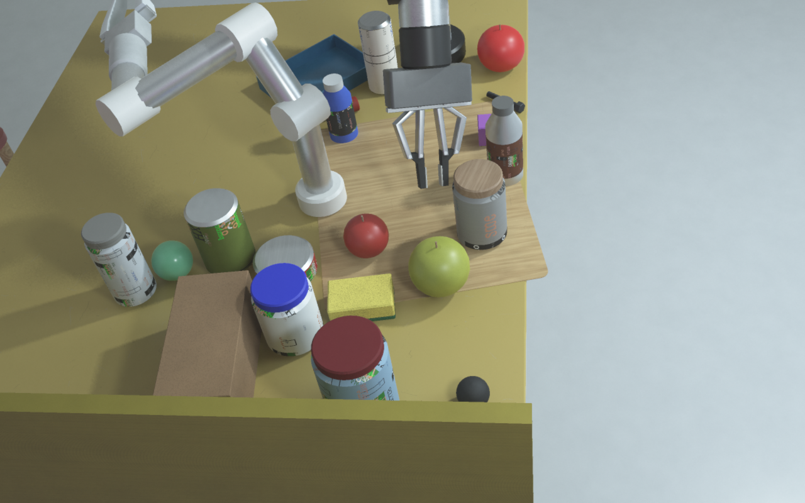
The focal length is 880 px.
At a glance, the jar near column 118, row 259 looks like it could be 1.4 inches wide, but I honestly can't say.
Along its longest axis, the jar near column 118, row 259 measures 5.4 inches.
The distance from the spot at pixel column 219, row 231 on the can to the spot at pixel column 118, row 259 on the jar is 5.3 inches.
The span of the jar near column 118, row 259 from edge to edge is 2.3 inches.
